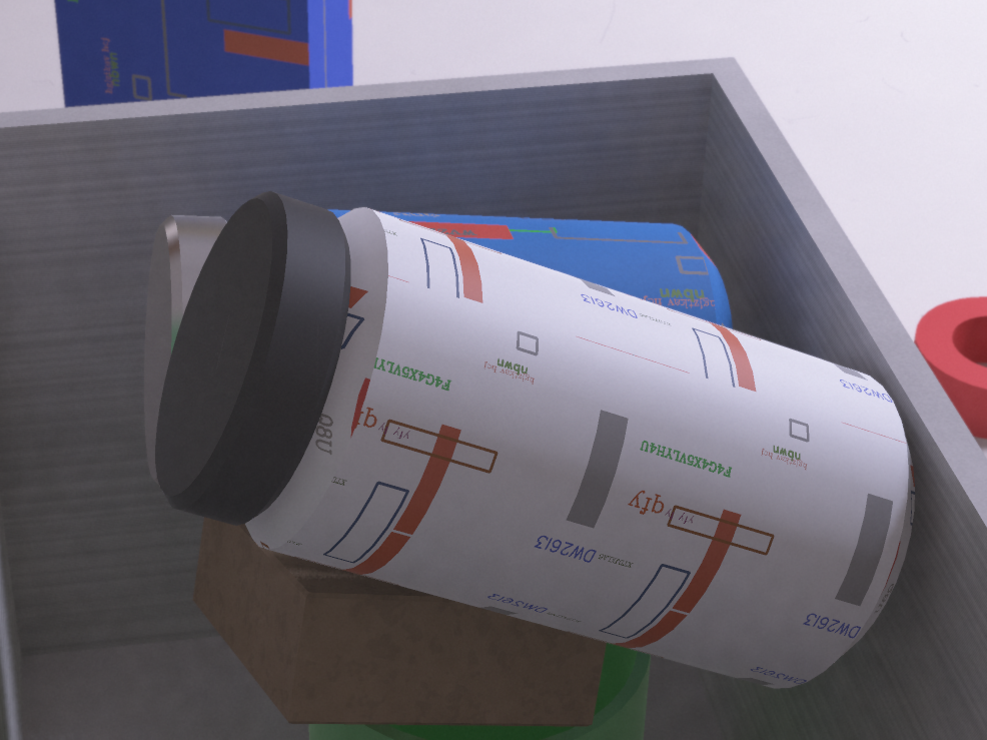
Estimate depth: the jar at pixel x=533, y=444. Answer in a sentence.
Its depth is about 375 millimeters.

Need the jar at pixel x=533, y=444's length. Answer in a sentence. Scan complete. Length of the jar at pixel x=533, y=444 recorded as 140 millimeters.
It's 140 millimeters long.

